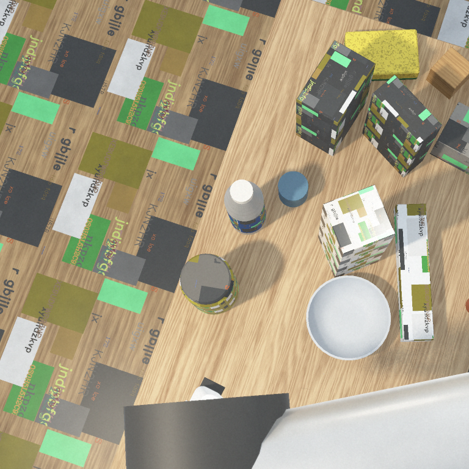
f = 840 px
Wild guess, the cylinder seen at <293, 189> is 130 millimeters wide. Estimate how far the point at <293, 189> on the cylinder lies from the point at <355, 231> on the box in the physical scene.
around 216 millimeters
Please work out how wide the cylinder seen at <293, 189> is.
around 43 millimeters
